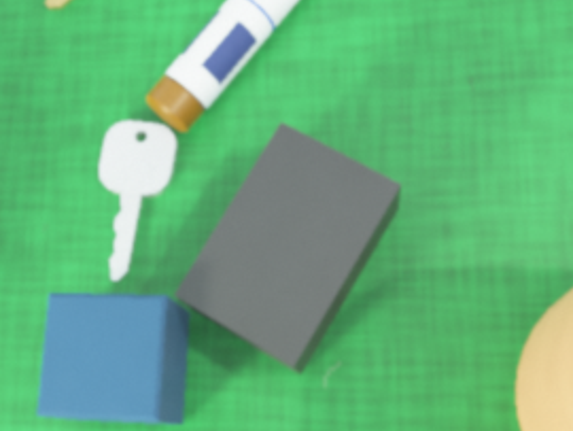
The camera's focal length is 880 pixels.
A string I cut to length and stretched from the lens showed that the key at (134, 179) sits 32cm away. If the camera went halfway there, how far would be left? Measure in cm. 16 centimeters
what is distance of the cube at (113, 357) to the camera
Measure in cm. 26.9 centimeters
